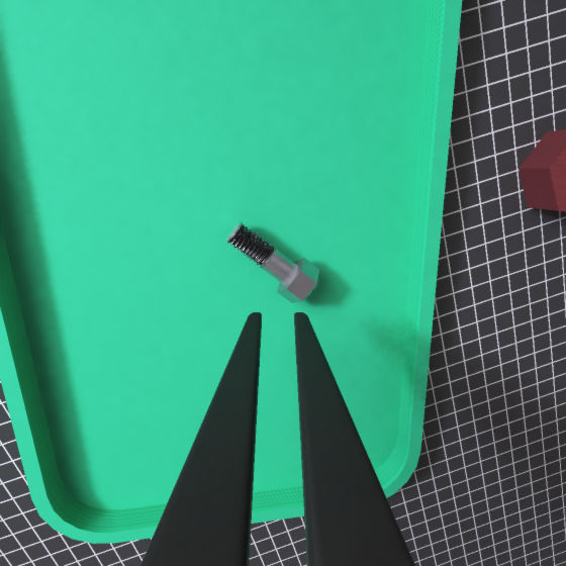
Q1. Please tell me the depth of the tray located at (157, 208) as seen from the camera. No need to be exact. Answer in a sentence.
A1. The camera sees the tray located at (157, 208) at a depth of 18 cm.

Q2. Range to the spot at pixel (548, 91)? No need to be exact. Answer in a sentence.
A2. Along the camera's viewing axis, the spot at pixel (548, 91) is 19 cm out.

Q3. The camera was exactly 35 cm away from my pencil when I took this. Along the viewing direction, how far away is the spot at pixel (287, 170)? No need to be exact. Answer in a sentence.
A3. The spot at pixel (287, 170) sits 18 cm from the camera.

